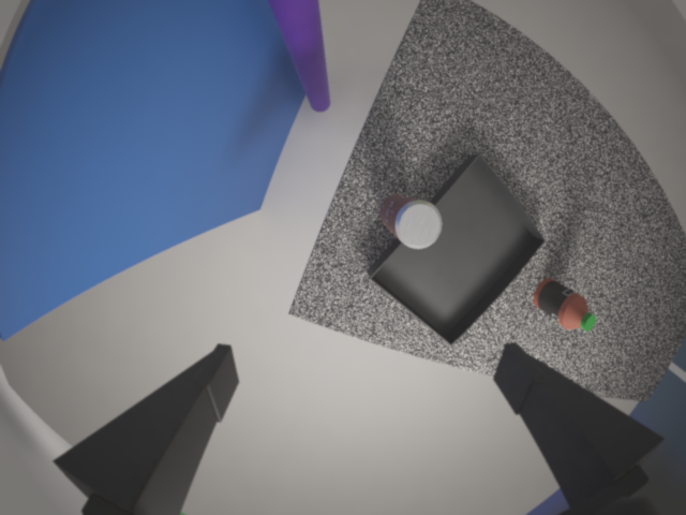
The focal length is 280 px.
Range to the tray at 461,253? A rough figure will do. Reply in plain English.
Maybe 43 cm.
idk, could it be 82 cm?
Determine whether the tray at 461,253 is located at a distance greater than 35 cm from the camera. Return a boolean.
True
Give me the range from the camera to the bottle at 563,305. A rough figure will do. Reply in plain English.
Somewhere near 37 cm.
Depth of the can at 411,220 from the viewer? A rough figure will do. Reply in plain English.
Close to 29 cm.
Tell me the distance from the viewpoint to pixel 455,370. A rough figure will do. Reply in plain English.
Maybe 147 cm.
